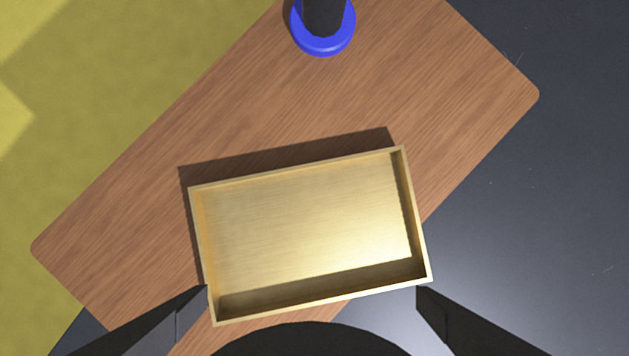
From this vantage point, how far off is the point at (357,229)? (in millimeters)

425

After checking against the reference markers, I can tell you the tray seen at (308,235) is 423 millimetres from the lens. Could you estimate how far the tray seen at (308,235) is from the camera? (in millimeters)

423

